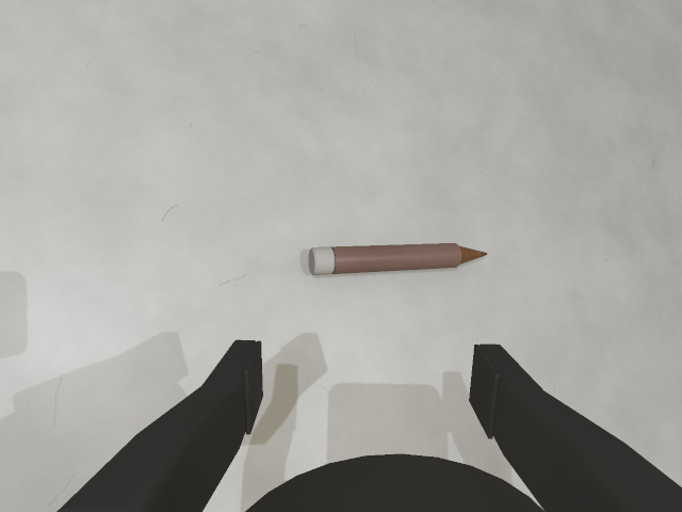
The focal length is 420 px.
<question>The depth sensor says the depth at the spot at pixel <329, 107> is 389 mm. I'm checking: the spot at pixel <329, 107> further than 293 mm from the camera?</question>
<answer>yes</answer>
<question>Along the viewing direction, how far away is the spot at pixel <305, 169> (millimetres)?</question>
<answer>365 mm.</answer>
